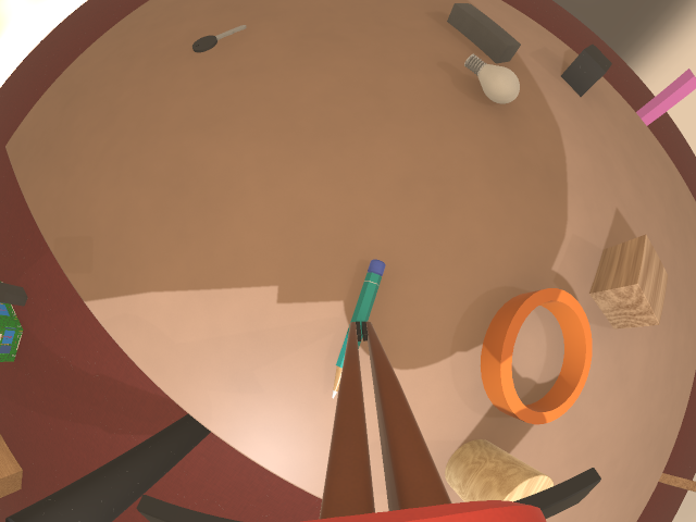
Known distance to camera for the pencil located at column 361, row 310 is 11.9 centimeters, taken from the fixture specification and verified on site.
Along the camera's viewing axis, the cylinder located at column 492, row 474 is 8.3 centimeters out.
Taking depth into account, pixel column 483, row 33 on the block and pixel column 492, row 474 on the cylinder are 29.1 centimeters apart.
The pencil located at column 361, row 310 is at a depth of 11.9 centimeters.
